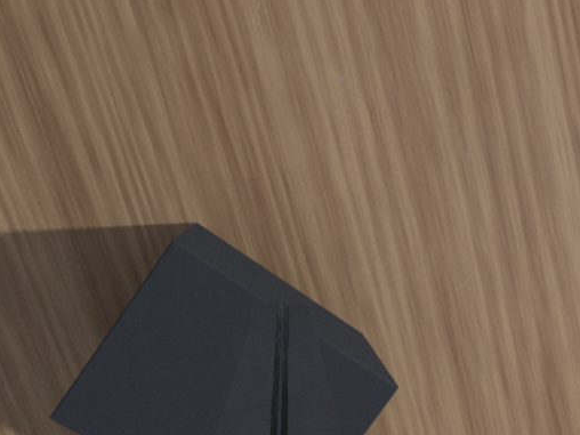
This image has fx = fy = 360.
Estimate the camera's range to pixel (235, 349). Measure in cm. 13.3cm
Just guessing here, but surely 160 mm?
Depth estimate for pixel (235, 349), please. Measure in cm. 13.3cm
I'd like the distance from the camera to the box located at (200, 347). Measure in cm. 13.2cm
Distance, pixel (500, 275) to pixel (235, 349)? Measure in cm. 14.7cm
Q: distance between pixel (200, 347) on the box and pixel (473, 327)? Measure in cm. 14.7cm
